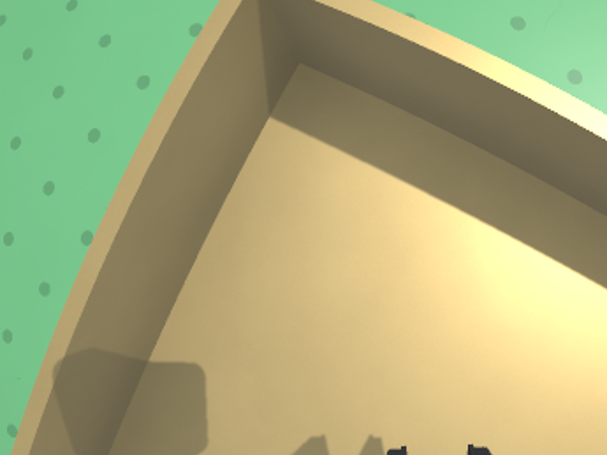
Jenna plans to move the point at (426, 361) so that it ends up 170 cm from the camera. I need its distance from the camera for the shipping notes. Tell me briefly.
In camera coordinates, the point at (426, 361) has a depth of 20.6 cm.
